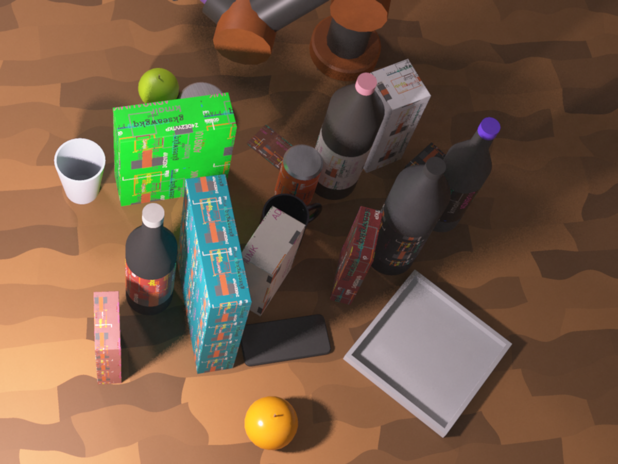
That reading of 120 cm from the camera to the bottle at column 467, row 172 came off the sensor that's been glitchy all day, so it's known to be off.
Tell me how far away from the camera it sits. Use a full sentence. The range from the camera to the bottle at column 467, row 172 is 171 cm.
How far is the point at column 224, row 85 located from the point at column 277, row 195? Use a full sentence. The segment joining the point at column 224, row 85 and the point at column 277, row 195 has a length of 29 cm.
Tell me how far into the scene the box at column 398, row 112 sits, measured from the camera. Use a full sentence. Relative to the camera, the box at column 398, row 112 sits at a depth of 175 cm.
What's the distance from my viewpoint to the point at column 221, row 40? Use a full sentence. The range from the camera to the point at column 221, row 40 is 180 cm.
